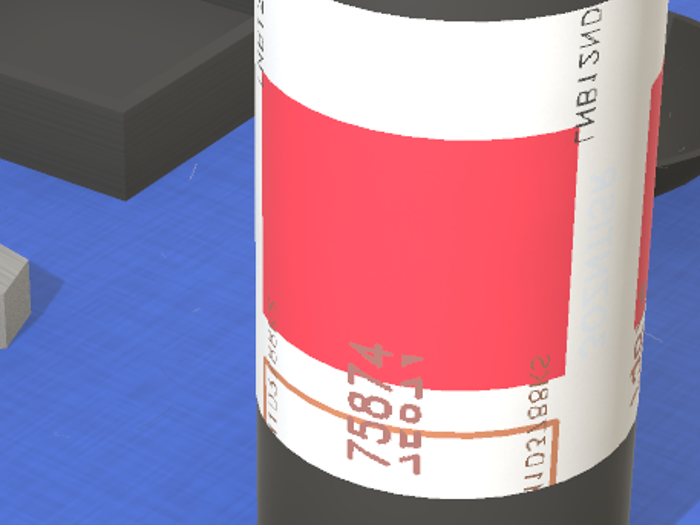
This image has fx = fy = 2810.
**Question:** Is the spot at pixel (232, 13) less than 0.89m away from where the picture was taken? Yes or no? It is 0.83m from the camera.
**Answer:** yes

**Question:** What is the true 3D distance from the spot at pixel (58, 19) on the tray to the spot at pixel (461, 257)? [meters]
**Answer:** 0.32

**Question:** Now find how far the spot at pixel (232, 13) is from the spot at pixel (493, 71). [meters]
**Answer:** 0.33

